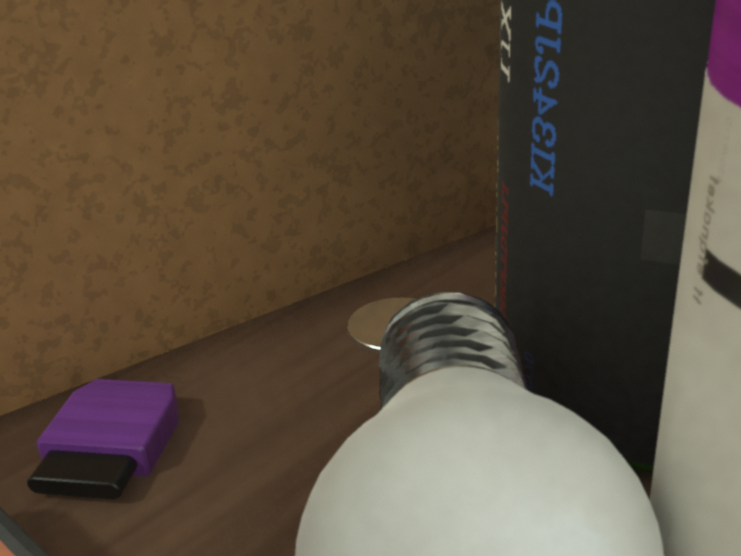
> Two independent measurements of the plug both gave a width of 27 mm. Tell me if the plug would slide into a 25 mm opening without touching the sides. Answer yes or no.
no
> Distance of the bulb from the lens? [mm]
The camera is 125 mm from the bulb.
